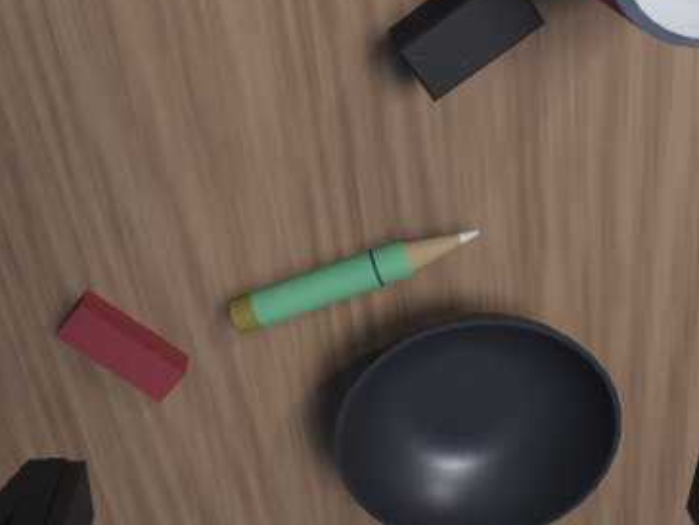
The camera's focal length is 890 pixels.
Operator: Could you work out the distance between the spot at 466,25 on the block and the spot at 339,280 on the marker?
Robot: around 0.136 m
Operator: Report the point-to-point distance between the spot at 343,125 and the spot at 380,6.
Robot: around 0.056 m
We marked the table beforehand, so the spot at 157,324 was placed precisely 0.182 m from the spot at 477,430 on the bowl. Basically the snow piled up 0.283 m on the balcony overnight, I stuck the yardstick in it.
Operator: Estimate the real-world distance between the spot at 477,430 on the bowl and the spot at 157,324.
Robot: 0.182 m
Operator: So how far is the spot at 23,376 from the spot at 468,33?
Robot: around 0.289 m
